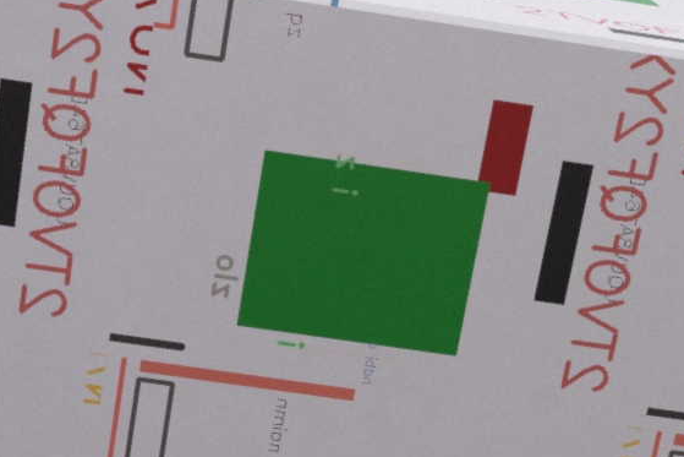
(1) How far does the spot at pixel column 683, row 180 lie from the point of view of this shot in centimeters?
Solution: 19.5 centimeters from the camera.
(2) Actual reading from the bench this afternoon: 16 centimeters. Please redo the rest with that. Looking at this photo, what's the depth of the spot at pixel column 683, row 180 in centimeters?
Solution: 16 centimeters, going by the figure you gave.
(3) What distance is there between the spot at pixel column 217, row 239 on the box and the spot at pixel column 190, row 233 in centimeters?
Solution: 0.2 centimeters
